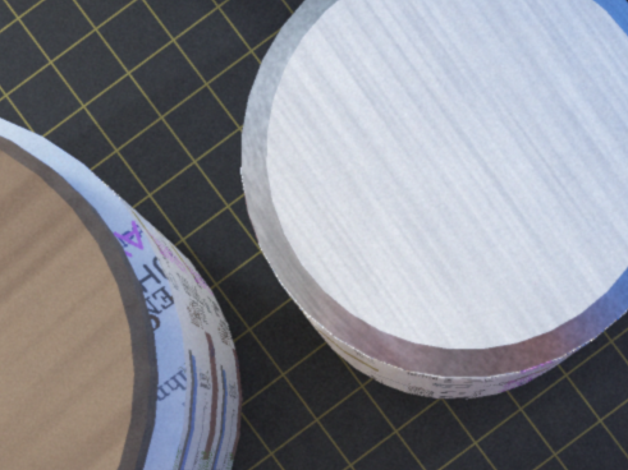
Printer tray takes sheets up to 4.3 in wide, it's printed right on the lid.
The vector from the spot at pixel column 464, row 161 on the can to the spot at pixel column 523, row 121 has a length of 0.4 in.
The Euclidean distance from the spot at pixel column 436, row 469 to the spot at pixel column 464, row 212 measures 5 in.
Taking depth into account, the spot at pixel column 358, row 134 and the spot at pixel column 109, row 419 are 2.2 in apart.
